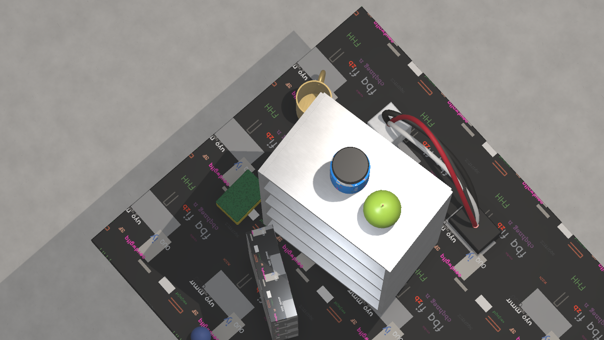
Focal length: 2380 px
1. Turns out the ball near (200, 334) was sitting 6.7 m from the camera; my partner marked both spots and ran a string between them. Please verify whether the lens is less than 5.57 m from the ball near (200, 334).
No
